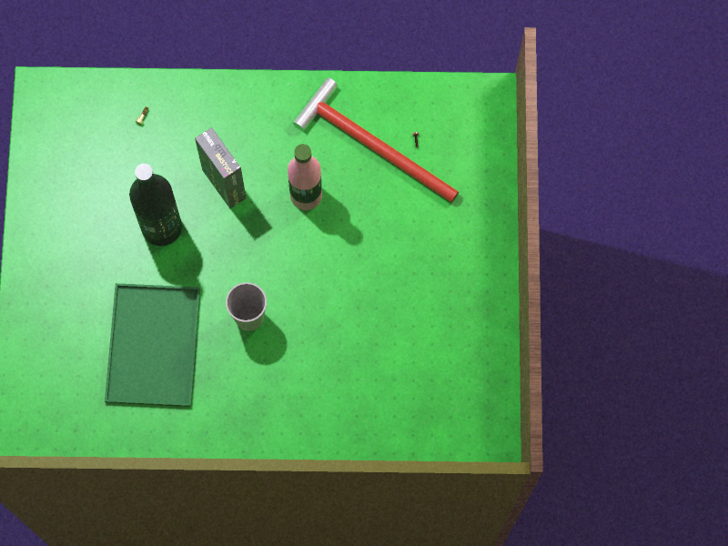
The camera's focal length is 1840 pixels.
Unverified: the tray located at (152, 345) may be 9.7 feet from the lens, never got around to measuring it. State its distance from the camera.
~11 feet.
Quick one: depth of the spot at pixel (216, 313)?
~11 feet.
